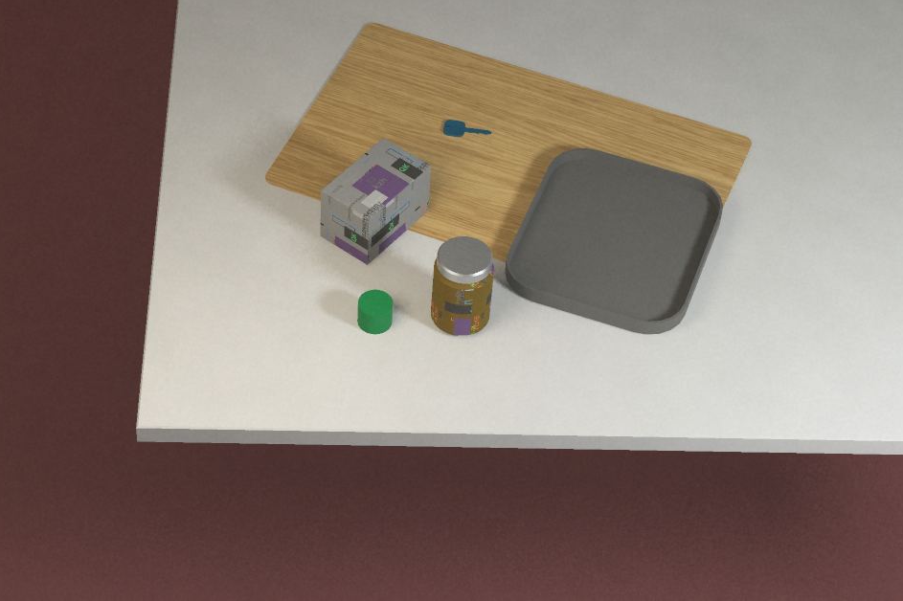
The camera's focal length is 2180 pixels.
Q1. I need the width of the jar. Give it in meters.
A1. 0.06 m

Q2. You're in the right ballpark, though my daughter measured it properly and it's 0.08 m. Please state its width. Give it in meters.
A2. 0.08 m

